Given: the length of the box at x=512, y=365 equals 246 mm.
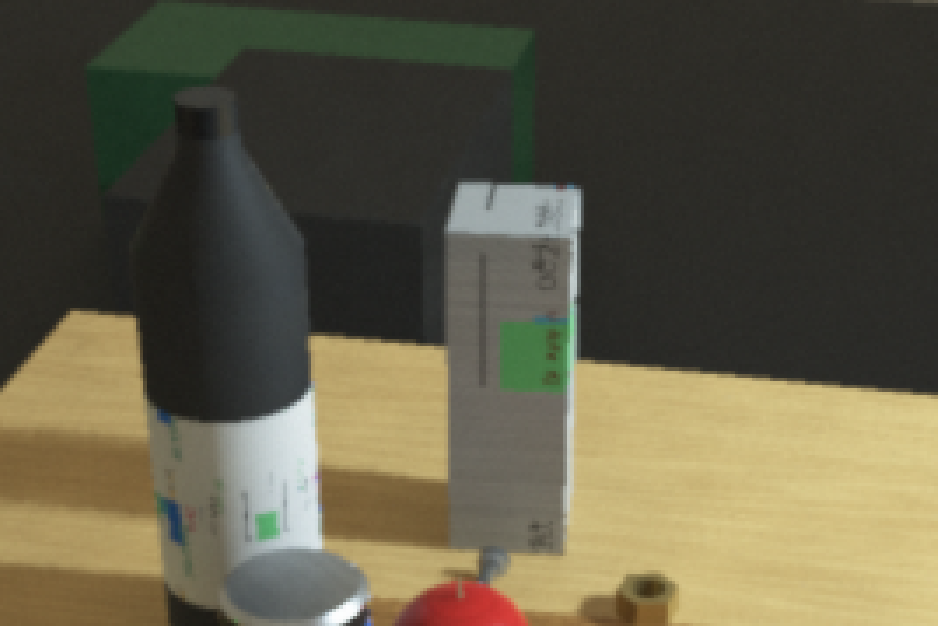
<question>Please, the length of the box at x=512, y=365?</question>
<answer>246 mm</answer>
